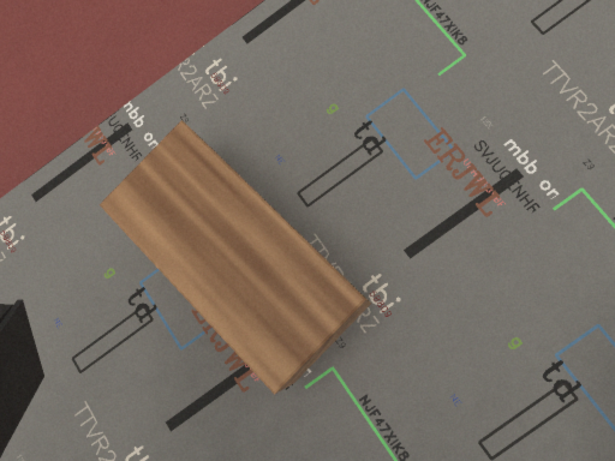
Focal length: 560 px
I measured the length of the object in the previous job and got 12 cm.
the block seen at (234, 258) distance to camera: 12.1 cm.
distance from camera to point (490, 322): 13.3 cm.
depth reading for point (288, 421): 13.7 cm.
